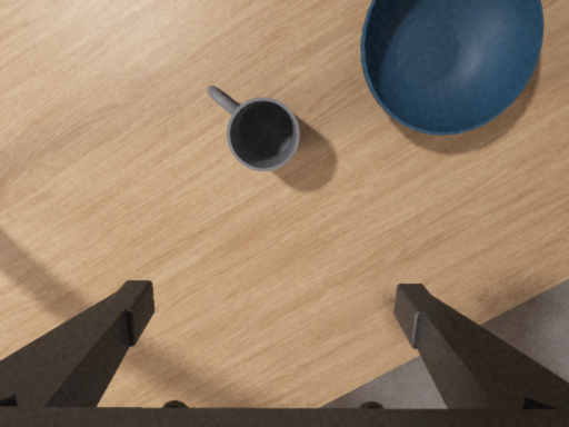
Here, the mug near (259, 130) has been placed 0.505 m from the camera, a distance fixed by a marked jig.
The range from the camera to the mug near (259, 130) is 0.505 m.
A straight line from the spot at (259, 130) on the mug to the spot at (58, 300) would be 0.391 m long.
